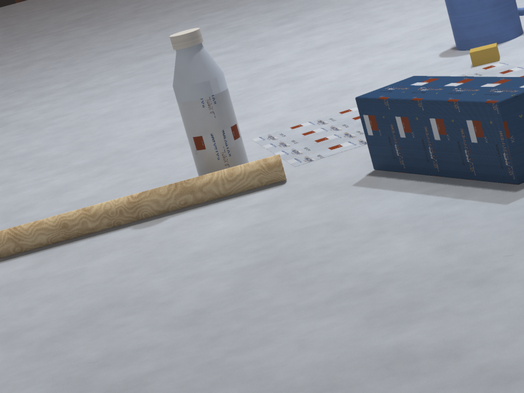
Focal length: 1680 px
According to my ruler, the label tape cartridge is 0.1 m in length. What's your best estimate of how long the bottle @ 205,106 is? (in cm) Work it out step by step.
Depth ≈ 159.5 cm
Edges: (184, 30), (223, 169)
Size in the image = sqrt((223 - 184)^2 + (169 - 30)^2) = 144 px
Real size = depth * size in the image / focal length = 159.5 * 144 / 1680 = 13.7 cm
